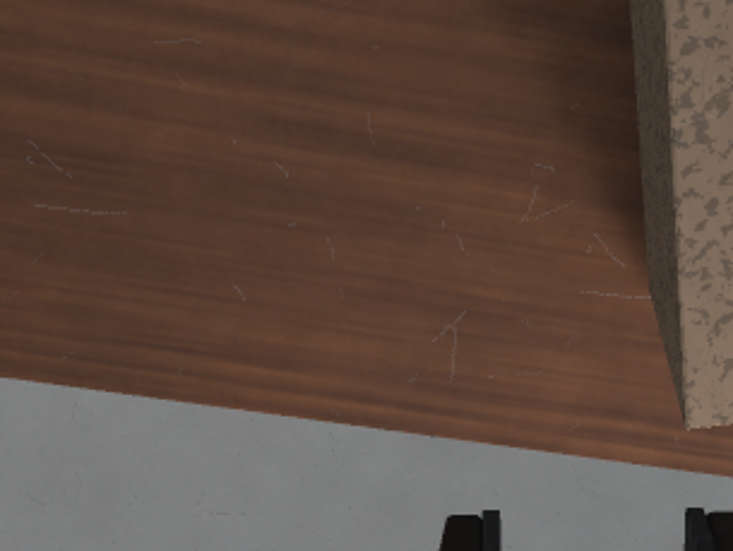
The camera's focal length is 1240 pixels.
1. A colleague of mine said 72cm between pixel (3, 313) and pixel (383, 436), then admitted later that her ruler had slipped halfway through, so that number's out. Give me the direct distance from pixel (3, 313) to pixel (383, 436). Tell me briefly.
Going straight from pixel (3, 313) to pixel (383, 436) covers 54.8cm.
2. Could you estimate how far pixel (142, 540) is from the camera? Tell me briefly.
Pixel (142, 540) sits 79.4cm from the camera.
